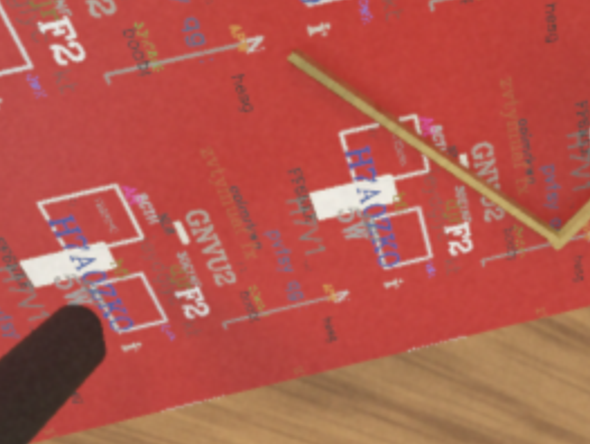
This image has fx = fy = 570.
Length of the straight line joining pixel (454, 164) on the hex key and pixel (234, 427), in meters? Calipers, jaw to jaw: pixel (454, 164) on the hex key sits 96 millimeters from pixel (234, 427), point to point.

0.096

